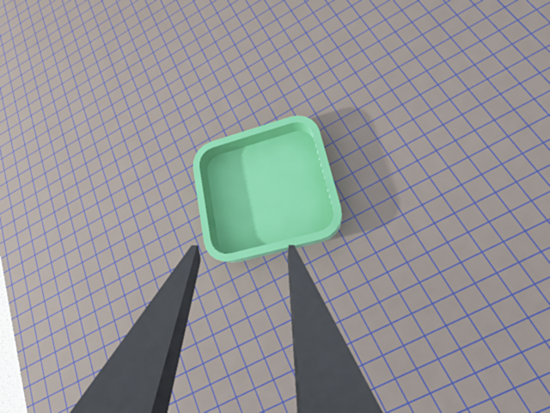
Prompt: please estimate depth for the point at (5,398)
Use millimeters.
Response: 1179 mm.

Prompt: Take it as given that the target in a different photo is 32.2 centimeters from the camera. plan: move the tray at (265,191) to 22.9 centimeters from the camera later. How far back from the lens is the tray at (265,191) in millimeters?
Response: 219 mm.

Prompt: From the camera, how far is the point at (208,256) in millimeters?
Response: 221 mm.

